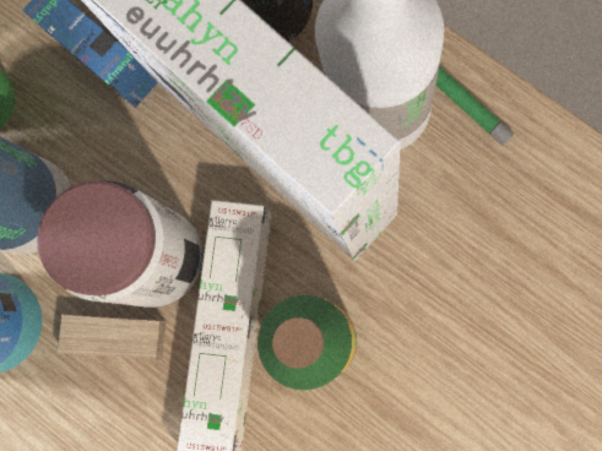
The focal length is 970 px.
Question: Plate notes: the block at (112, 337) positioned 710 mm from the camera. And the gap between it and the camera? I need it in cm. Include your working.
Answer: Depth ~ 71.0 cm (your figure)
No estimate is needed, so the answer is 71.0 cm.
